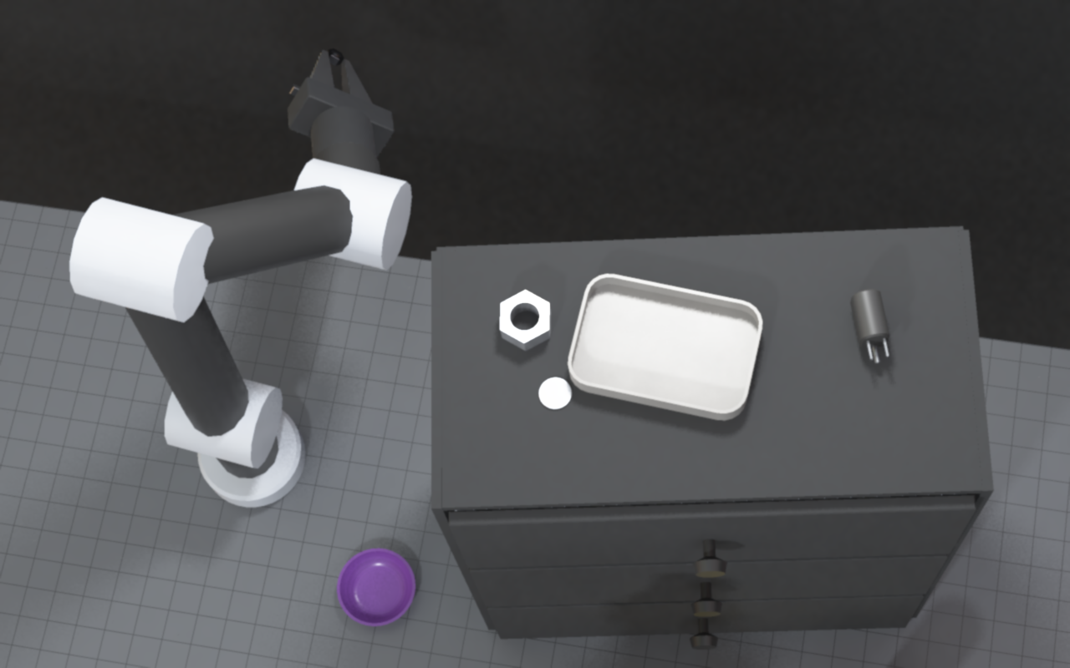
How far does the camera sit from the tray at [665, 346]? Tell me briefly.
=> About 1.56 m from the camera.
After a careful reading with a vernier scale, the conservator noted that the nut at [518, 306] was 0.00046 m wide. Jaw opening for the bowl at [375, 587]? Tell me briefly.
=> 0.08 m, roughly.
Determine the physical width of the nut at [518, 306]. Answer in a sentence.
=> It looks closer to 0.04 m, so I'd double-check that 0.00046 m.
